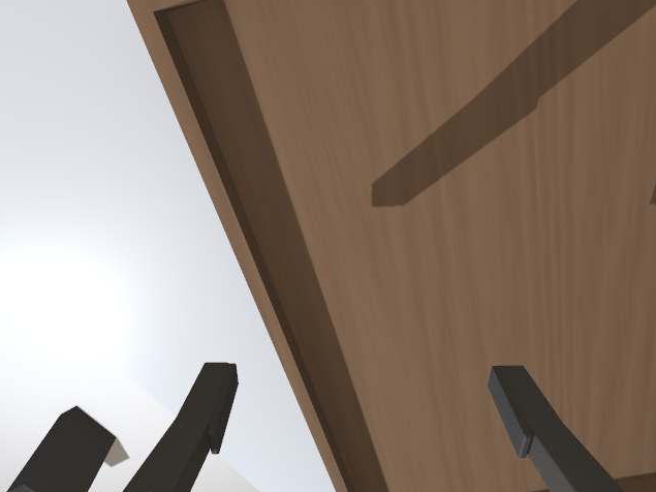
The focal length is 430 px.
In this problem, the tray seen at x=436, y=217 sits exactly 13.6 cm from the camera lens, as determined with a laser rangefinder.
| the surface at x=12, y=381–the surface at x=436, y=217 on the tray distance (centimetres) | 130.8 |
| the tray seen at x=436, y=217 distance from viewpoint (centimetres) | 13.6 |
